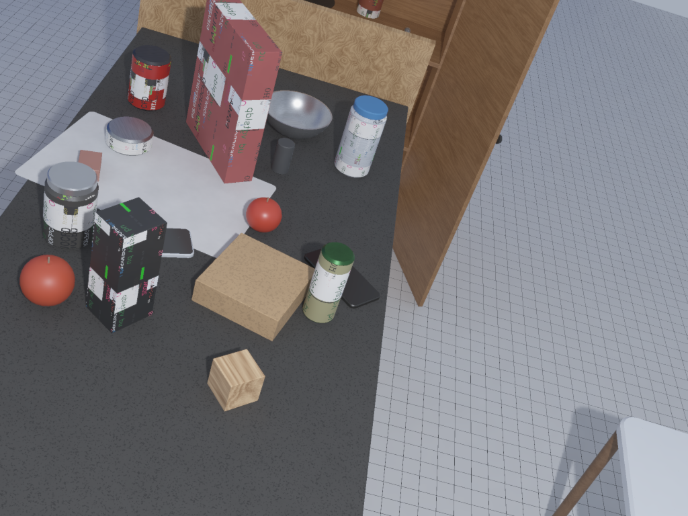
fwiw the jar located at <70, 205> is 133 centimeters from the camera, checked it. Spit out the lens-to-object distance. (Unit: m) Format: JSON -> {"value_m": 1.33}
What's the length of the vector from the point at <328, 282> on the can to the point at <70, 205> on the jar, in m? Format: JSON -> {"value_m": 0.43}
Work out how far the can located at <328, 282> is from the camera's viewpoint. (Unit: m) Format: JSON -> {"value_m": 1.36}
